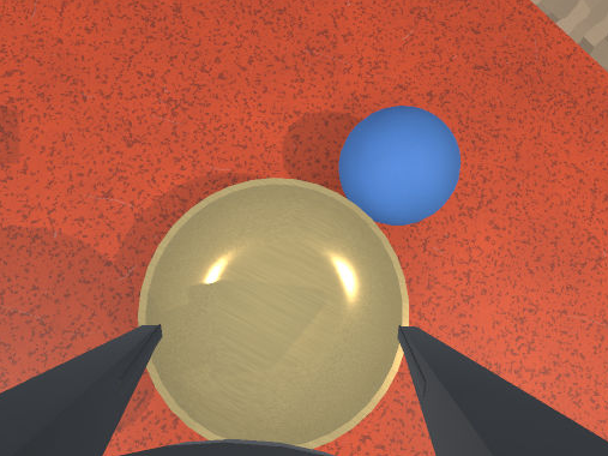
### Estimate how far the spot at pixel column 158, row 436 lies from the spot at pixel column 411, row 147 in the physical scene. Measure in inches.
Around 6.9 inches.

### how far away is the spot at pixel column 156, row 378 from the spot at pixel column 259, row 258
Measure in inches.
approx 2.8 inches

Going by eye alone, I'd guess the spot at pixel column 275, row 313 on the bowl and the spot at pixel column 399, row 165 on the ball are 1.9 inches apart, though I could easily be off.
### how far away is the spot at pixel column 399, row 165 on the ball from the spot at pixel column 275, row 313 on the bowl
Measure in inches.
It's about 3.7 inches.

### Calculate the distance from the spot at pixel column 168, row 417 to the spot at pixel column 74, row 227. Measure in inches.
4.2 inches

